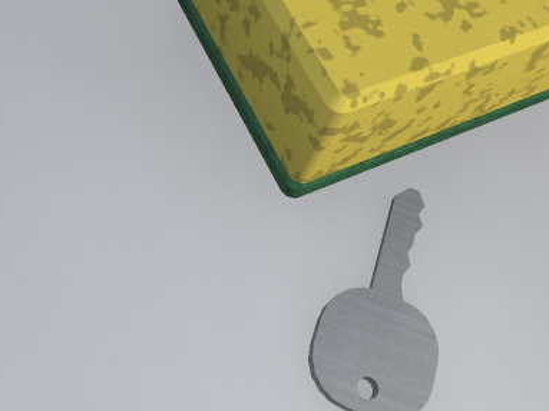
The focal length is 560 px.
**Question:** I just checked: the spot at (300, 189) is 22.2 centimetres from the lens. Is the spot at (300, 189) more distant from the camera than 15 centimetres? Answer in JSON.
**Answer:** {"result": true}

